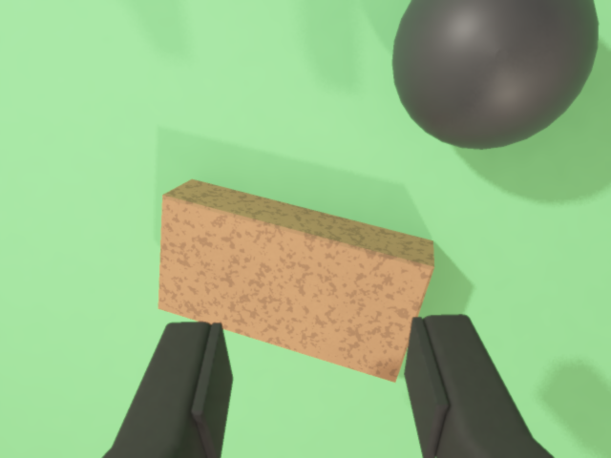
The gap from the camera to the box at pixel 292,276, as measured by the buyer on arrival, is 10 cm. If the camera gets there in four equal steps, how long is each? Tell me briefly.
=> That would be 2.5 cm.
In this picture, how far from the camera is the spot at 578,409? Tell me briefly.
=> The camera is 11.2 cm from the spot at 578,409.
